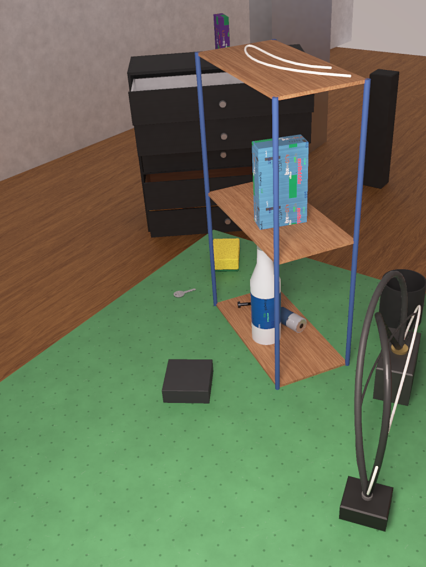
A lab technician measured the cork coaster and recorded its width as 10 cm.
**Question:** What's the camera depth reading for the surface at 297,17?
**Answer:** I'd say 327.4 cm.

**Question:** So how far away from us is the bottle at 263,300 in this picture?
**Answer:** Somewhere near 125.1 cm.

